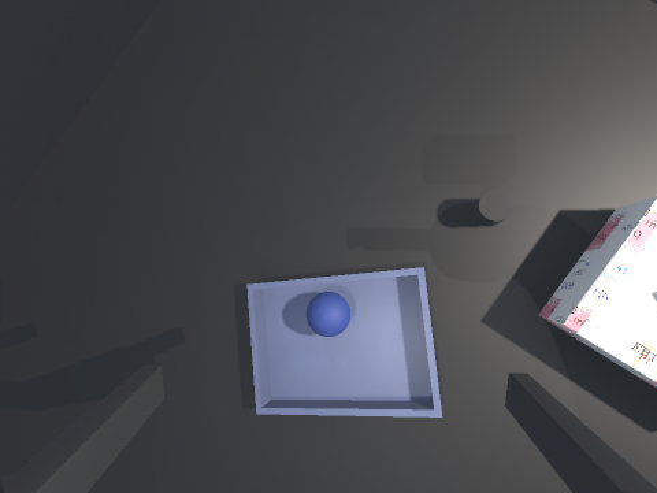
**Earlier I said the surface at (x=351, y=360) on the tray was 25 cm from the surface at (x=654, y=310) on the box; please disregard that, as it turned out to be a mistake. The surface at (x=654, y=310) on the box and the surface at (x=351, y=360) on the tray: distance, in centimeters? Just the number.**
23.6

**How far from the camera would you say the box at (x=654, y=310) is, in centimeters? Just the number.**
23

